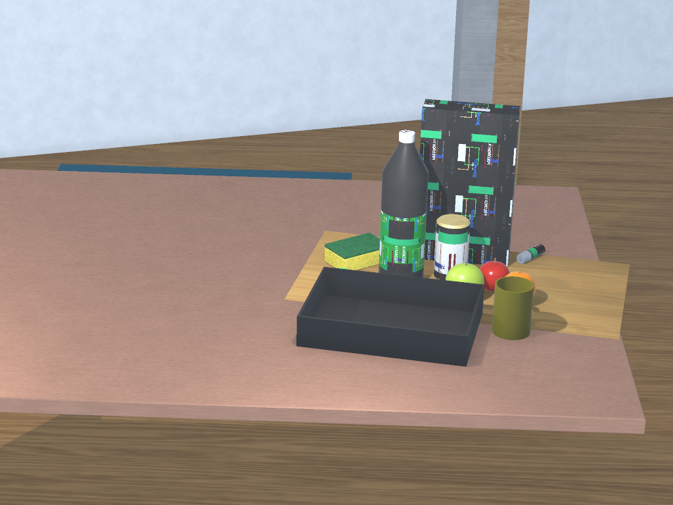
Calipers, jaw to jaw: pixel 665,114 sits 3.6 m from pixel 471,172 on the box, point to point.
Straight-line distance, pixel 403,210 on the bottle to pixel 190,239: 0.51 m.
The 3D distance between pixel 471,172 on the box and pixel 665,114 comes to 3.6 m.
